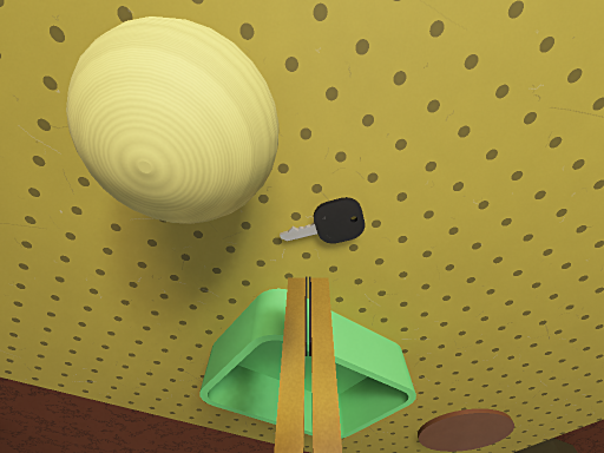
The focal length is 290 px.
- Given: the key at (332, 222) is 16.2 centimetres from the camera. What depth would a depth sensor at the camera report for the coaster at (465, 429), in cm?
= 31.7
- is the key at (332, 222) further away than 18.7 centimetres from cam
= No
